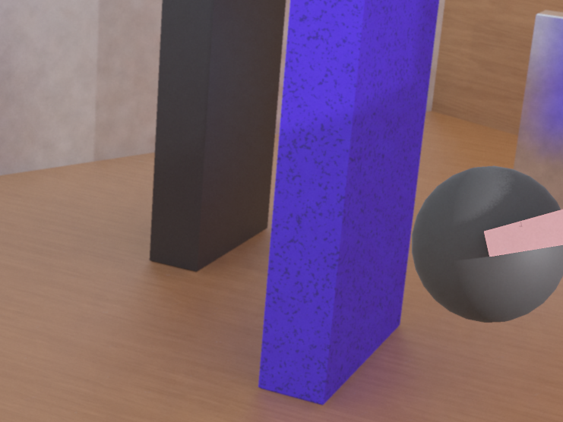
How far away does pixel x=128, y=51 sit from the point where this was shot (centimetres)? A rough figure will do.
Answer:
389
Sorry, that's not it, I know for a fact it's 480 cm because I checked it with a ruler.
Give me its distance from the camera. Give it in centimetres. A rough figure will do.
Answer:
480
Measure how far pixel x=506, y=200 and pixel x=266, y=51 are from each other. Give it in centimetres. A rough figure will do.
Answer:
350
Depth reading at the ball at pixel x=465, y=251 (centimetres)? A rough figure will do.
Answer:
41
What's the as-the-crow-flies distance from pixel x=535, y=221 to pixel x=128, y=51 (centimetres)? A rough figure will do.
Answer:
451
